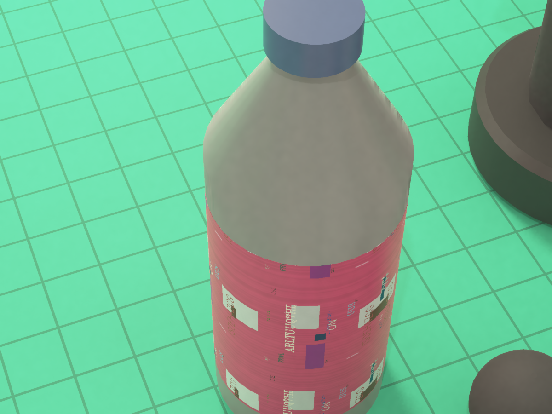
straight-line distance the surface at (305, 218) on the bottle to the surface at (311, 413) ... 11.6 centimeters
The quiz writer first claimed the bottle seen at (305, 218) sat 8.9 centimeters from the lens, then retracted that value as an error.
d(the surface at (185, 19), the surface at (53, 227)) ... 15.3 centimeters
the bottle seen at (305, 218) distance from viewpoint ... 36.7 centimeters
